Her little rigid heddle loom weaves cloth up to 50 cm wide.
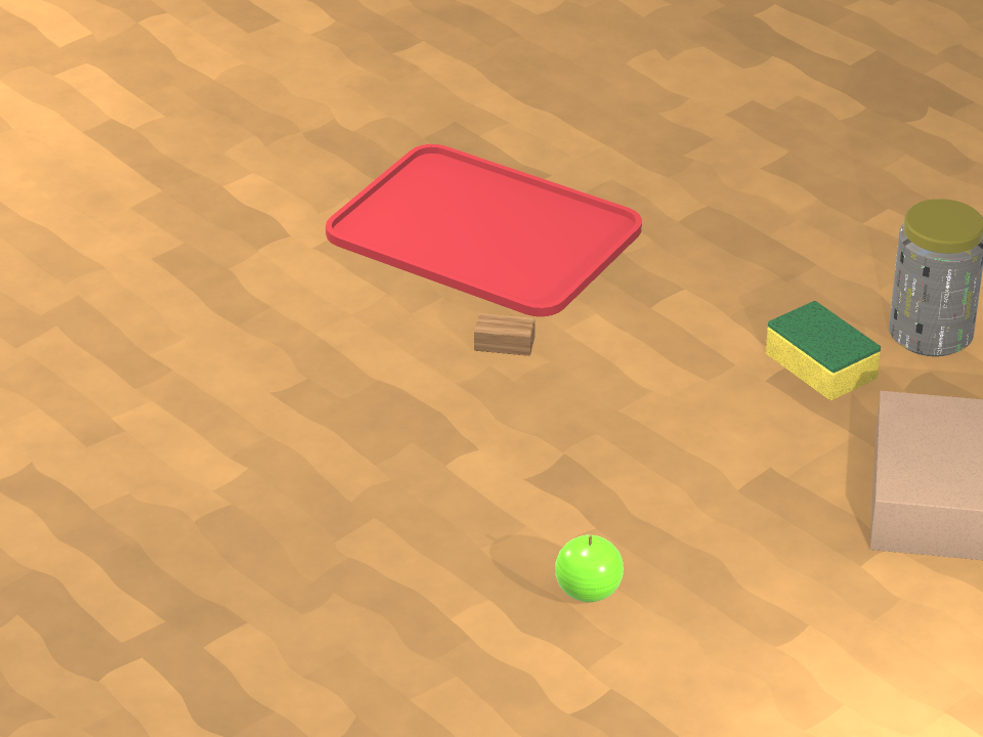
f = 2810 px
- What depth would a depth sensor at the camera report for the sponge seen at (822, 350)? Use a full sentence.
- The sponge seen at (822, 350) sits 277 cm from the camera.
